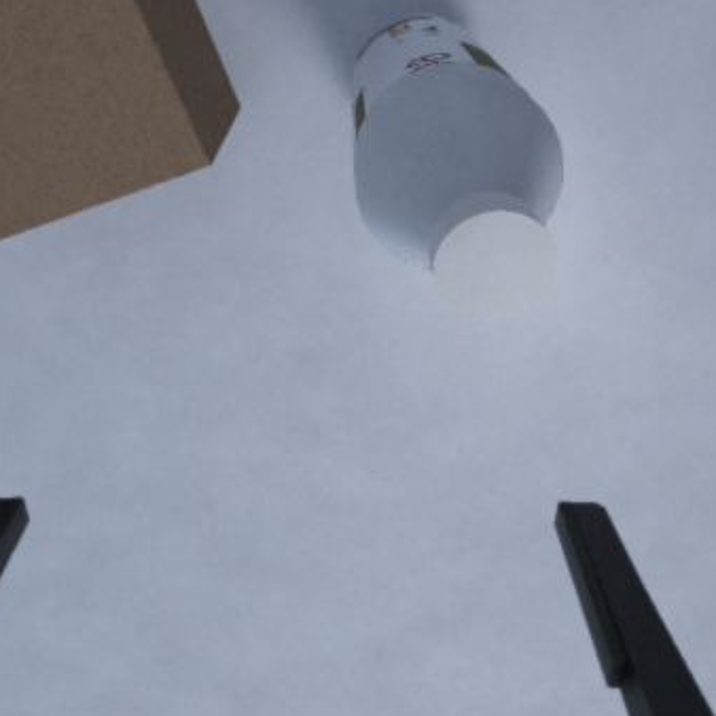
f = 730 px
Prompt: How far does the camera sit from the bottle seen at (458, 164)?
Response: 19.2 cm

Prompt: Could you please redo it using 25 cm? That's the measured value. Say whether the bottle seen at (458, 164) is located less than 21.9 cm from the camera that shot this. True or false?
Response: false

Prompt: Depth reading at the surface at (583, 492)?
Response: 64.8 cm

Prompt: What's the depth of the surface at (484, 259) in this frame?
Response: 22.7 cm

